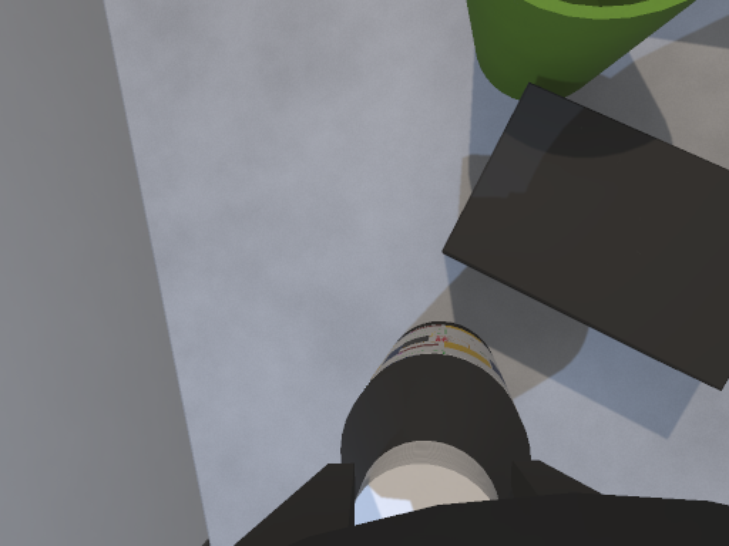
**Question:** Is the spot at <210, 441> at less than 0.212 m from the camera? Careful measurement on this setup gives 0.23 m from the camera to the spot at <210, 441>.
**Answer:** no

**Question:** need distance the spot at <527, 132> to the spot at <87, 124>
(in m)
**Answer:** 0.645

